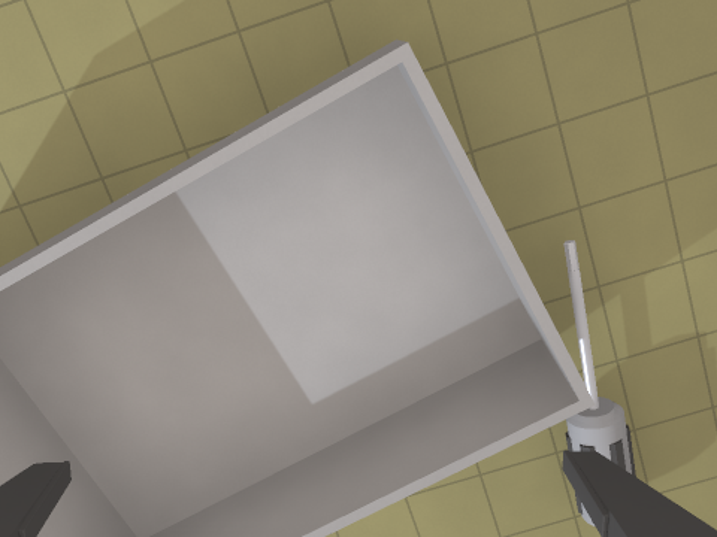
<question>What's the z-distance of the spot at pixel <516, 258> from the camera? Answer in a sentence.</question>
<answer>Relative to the camera, the spot at pixel <516, 258> sits at a depth of 21.8 centimetres.</answer>
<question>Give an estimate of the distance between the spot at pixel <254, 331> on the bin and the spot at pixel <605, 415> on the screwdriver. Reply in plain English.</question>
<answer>Straight-line distance, the spot at pixel <254, 331> on the bin to the spot at pixel <605, 415> on the screwdriver: 12.7 centimetres.</answer>
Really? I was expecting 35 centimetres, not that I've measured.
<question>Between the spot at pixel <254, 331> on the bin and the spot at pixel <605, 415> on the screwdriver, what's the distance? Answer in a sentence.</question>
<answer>The direct distance between the spot at pixel <254, 331> on the bin and the spot at pixel <605, 415> on the screwdriver works out to 12.7 centimetres.</answer>
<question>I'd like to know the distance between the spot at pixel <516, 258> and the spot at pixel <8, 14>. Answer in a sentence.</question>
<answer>As the crow flies, the spot at pixel <516, 258> to the spot at pixel <8, 14> is 17.6 centimetres.</answer>
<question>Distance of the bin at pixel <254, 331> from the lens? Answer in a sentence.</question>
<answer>The bin at pixel <254, 331> sits 27.5 centimetres from the camera.</answer>
